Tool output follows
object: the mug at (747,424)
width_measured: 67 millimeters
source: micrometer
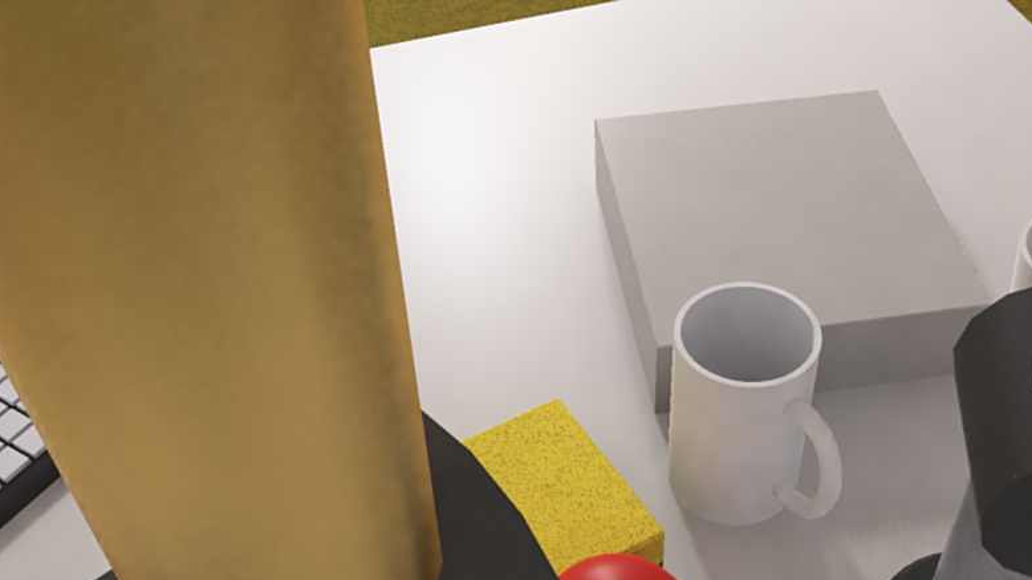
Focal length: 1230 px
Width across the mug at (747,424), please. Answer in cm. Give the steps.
Actual size ~ 6.7 cm (from the question)
So the width is 6.7 cm.
